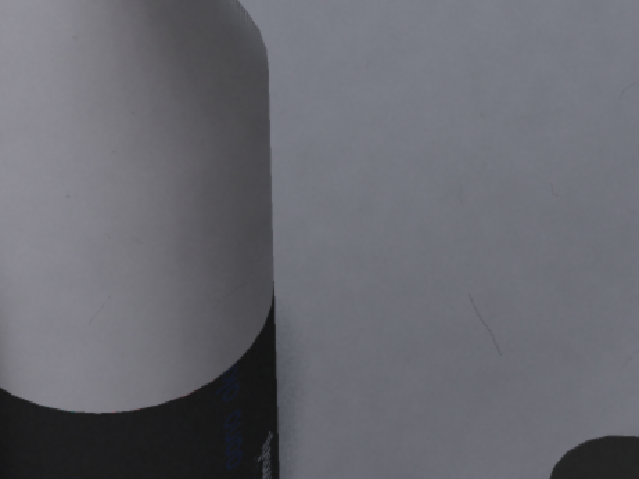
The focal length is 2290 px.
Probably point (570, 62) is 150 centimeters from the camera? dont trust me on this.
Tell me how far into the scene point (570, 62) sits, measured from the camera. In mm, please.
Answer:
around 902mm
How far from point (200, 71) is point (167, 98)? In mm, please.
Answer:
around 11mm
